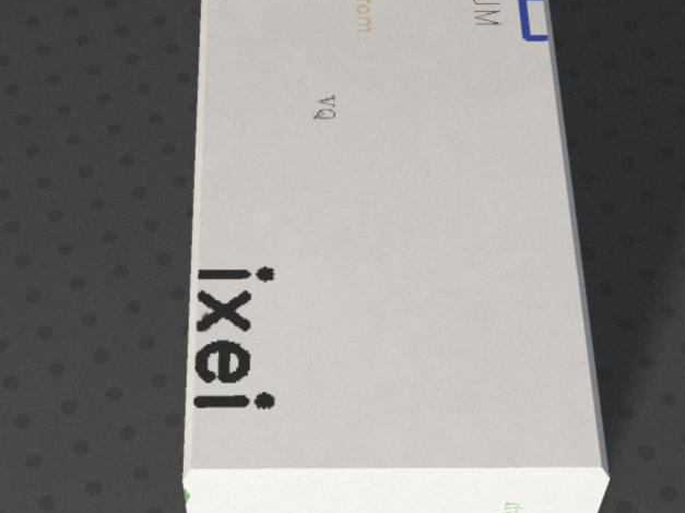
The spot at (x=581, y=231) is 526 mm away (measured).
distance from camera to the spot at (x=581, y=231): 526 mm
